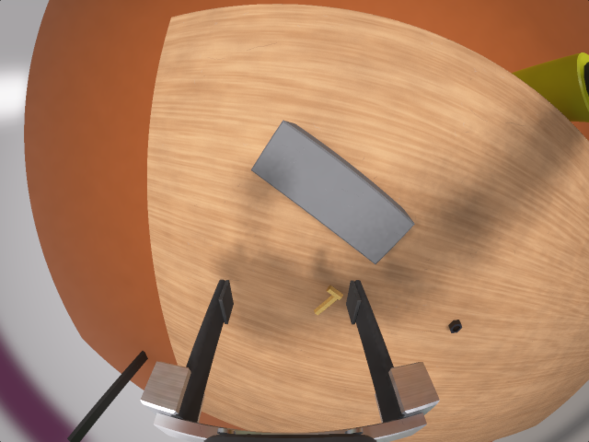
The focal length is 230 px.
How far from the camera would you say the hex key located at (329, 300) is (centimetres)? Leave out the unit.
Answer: 23.5
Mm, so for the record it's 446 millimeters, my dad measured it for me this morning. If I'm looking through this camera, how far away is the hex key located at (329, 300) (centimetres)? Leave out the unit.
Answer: 44.6
